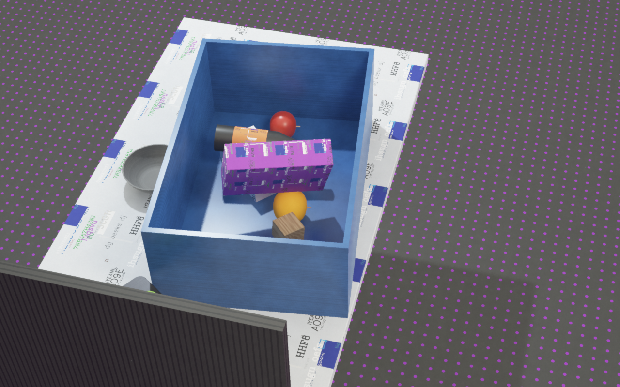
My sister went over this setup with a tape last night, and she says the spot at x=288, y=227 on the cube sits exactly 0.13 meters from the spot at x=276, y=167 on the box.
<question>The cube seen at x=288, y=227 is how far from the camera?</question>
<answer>~2.06 meters.</answer>
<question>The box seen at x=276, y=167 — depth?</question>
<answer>~2.02 meters.</answer>
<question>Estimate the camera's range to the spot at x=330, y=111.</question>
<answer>~2.43 meters.</answer>
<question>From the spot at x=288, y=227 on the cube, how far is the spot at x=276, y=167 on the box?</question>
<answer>0.13 meters.</answer>
